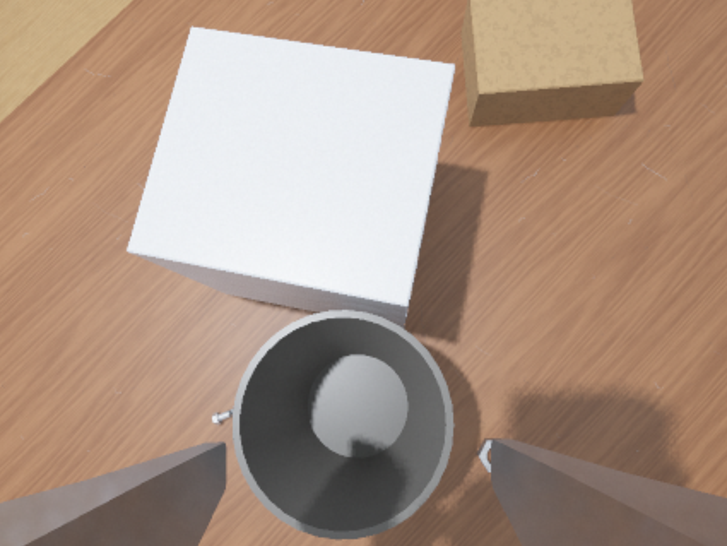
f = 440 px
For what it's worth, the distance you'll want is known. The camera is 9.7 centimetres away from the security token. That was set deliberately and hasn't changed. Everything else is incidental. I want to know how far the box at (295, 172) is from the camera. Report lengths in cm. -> 17.1 centimetres
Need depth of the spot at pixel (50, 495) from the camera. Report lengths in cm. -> 7.2 centimetres
